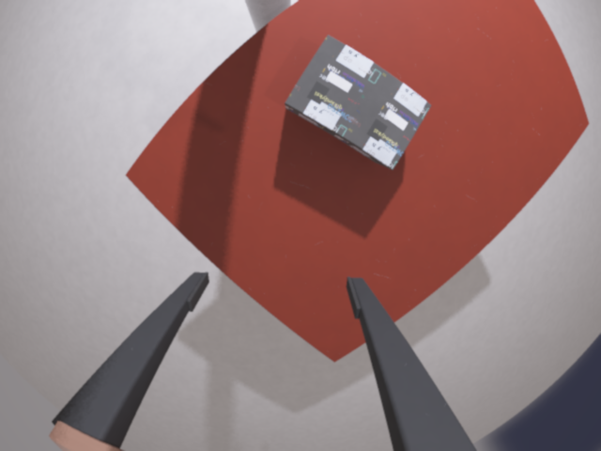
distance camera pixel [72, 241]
1258 mm
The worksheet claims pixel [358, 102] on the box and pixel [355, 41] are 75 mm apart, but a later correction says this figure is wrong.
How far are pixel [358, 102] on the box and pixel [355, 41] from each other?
138 mm
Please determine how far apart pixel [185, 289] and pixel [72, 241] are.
1757 mm
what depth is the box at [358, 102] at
308 mm
